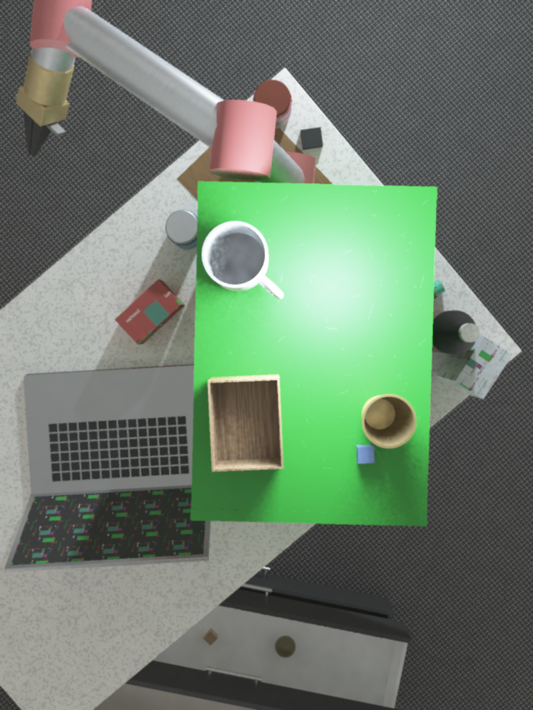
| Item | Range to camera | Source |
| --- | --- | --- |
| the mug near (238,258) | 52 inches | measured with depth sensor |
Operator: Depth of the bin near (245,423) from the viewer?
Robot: 52.3 inches
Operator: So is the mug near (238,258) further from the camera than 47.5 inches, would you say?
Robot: yes
